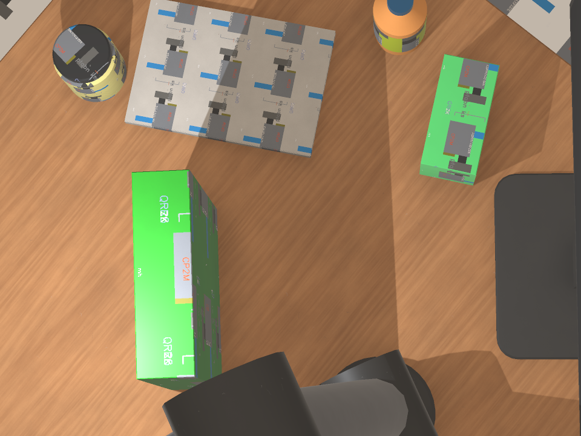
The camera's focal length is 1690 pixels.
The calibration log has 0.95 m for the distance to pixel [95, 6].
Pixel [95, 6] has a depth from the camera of 0.95 m.
